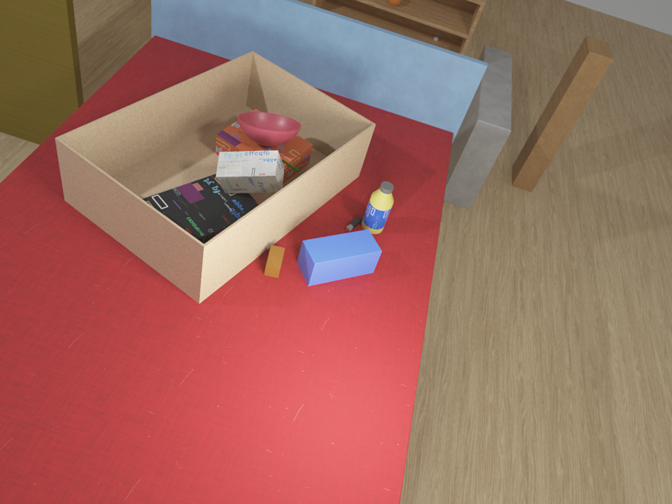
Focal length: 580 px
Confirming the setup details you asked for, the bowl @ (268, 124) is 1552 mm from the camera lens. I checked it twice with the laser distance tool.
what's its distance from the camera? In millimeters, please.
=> 1552 mm, going by the figure you gave.
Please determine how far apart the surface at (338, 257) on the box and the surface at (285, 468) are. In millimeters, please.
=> It comes to 469 mm.
